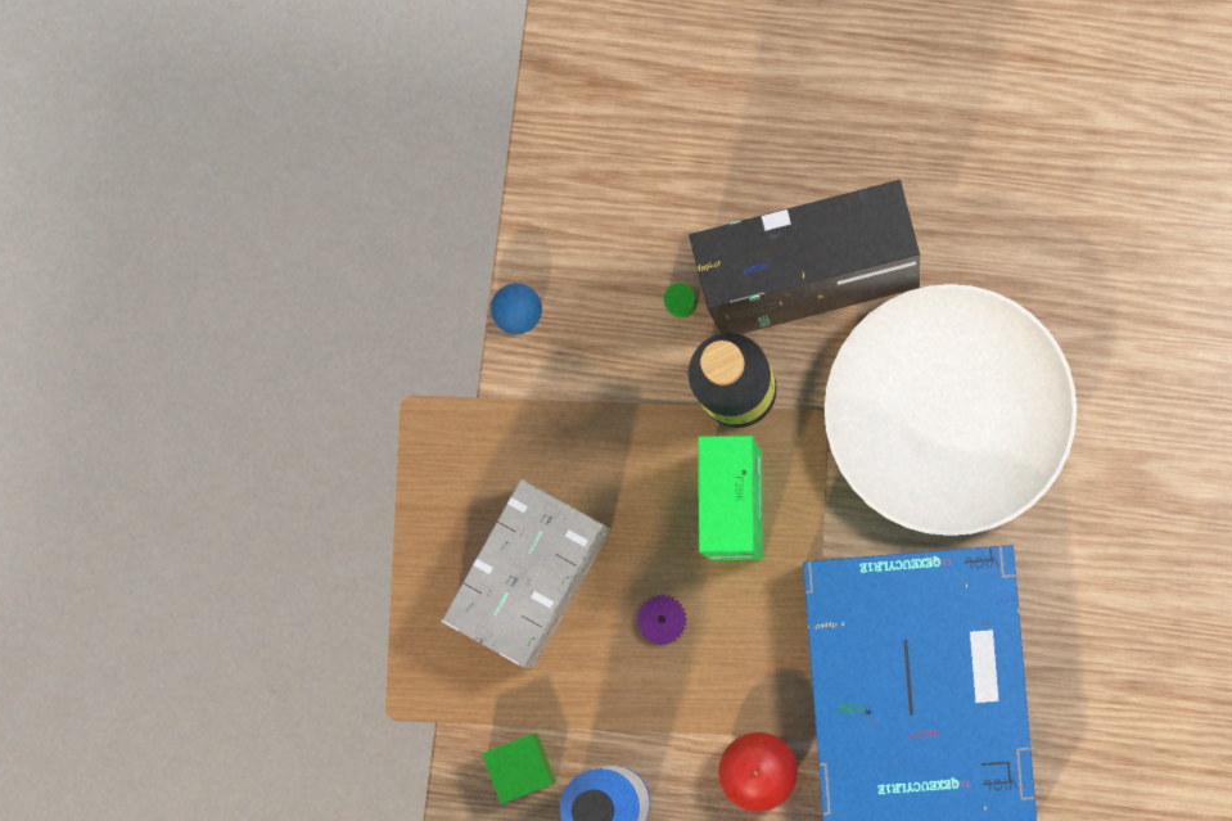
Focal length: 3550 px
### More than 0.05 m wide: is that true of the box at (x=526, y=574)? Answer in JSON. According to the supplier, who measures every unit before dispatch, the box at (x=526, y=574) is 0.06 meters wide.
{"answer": true}

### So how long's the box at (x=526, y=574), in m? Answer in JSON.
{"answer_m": 0.09}

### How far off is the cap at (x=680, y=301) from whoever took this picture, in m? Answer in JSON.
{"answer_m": 2.11}

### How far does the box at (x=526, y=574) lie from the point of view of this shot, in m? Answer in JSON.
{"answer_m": 2.06}

